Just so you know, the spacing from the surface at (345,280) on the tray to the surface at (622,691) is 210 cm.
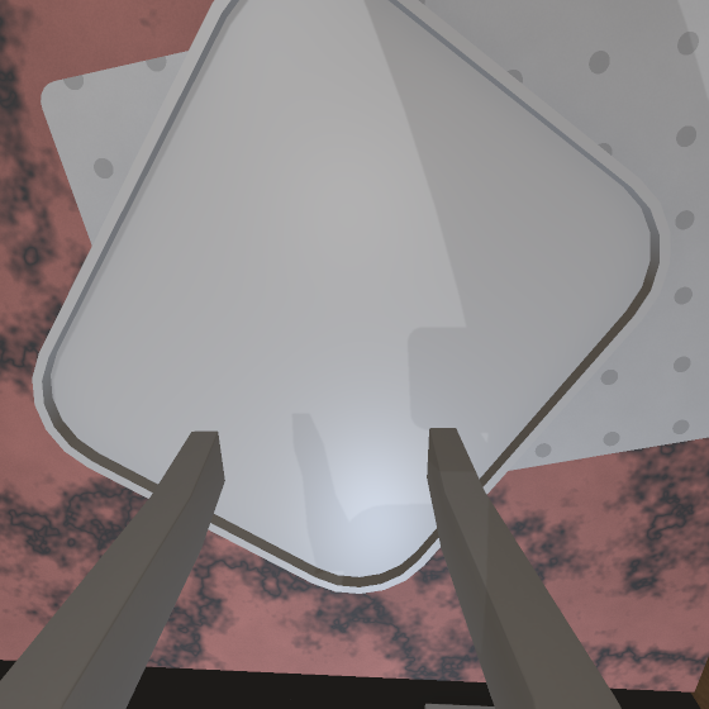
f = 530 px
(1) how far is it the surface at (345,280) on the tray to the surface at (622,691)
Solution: 210 cm
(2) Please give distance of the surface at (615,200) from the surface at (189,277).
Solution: approx. 21.6 cm
